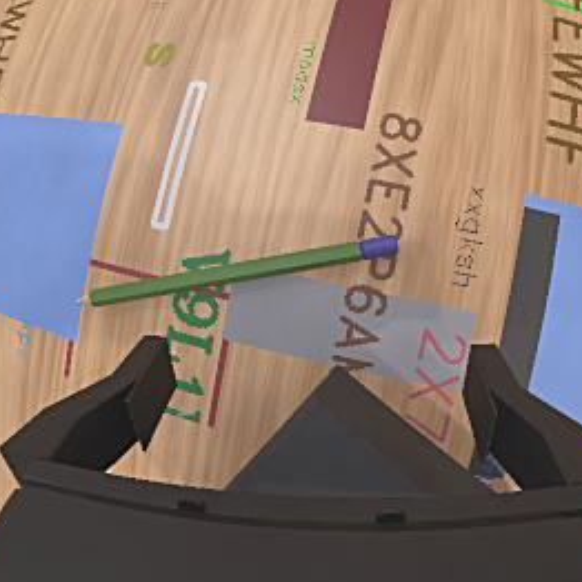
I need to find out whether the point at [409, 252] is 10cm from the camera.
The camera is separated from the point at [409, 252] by 16.8cm.
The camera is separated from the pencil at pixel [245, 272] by 17.2cm.
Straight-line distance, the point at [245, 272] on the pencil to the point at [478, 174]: 9.5cm.
